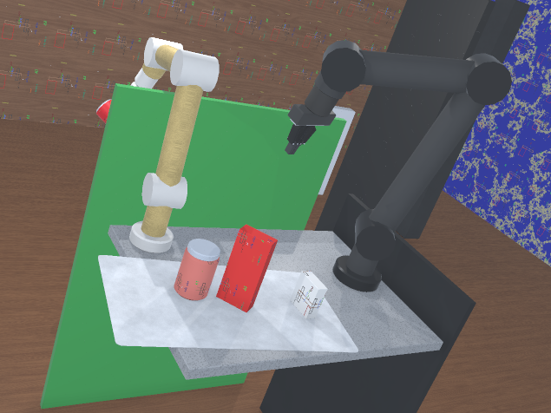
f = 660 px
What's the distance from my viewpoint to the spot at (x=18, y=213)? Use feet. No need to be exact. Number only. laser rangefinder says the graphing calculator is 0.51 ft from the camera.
10

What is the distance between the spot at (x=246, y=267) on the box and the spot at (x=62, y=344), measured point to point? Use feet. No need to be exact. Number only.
3

